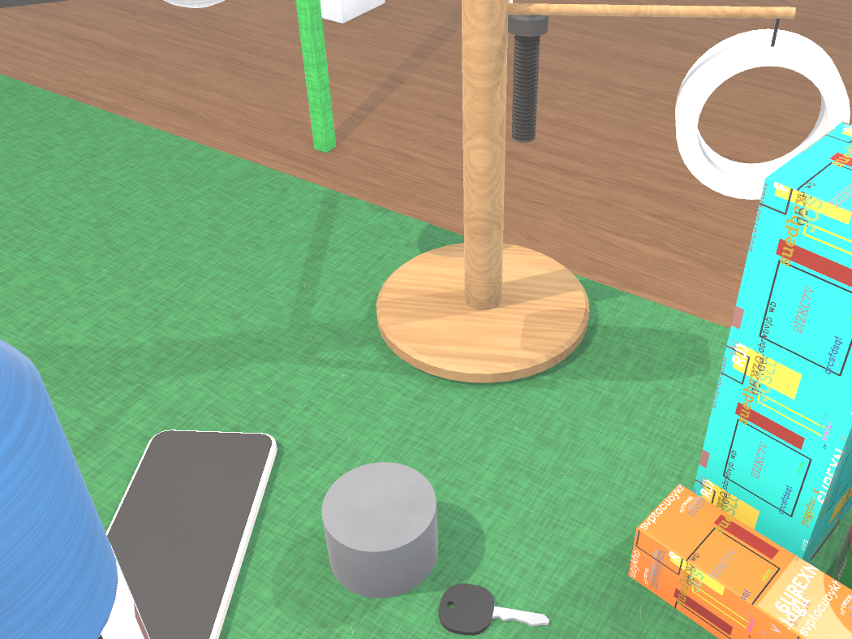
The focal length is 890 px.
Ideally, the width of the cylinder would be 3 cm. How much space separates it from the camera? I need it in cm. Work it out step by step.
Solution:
True size ≈ 5.6 cm
Endpoints: (324, 533), (436, 527)
Size in the image = √((436 - 324)² + (533 - 527)²) = 112 px
Depth = focal length · true size / size in the image = 890 · 5.6 / 112 = 44.5 cm
